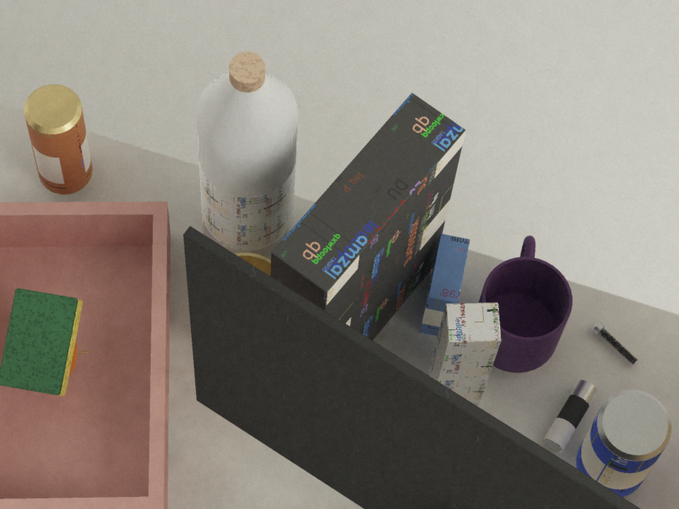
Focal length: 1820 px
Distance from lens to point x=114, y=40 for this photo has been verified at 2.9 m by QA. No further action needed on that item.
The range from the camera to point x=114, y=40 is 2.9 m.
